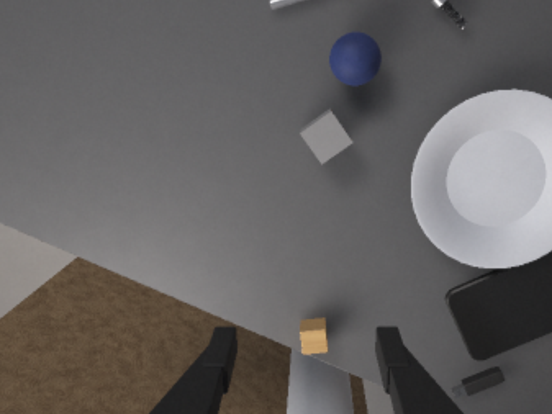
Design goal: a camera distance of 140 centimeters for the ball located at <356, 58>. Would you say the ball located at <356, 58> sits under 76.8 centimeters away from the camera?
Yep
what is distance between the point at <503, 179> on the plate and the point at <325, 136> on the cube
Somewhere around 16 centimeters.
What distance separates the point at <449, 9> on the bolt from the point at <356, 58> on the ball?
About 8.9 centimeters, straight-line.
